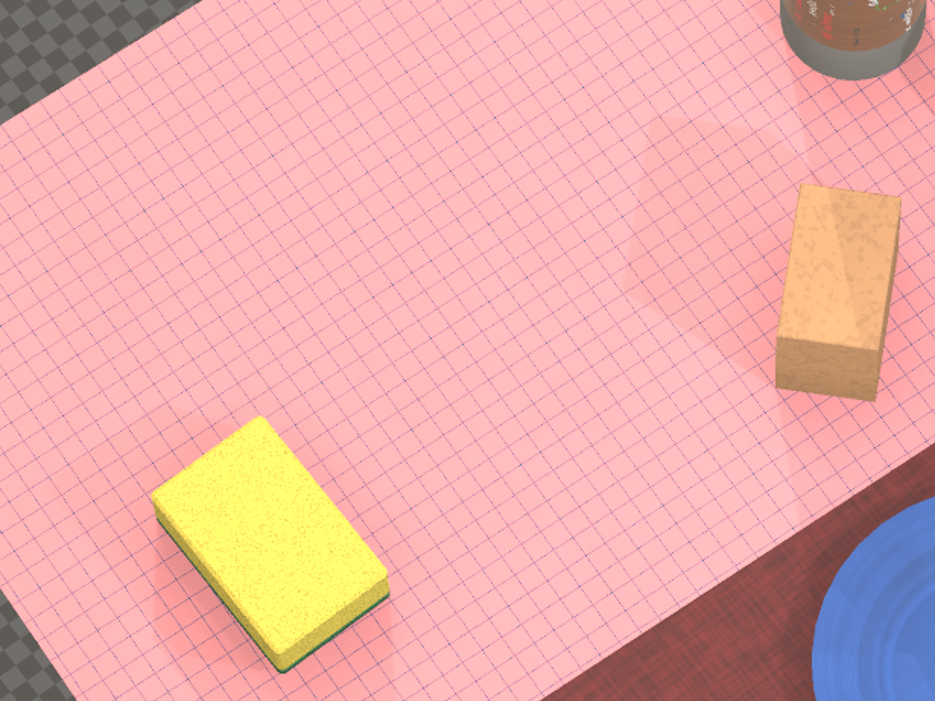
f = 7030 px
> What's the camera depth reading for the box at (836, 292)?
3.52 m
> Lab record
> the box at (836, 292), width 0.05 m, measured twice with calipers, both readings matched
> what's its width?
0.05 m
